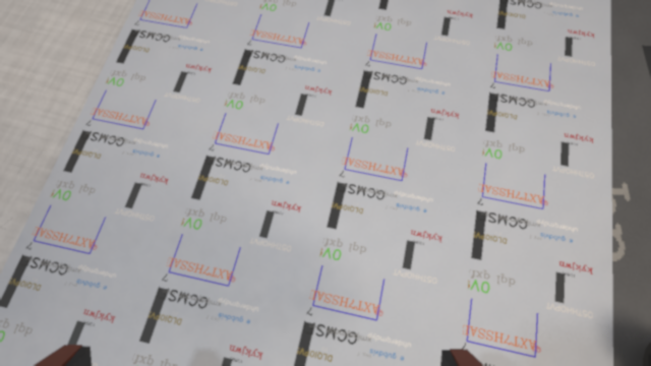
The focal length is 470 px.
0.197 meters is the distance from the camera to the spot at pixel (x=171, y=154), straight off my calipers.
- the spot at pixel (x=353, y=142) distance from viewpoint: 0.198 meters.
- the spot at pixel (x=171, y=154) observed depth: 0.197 meters.
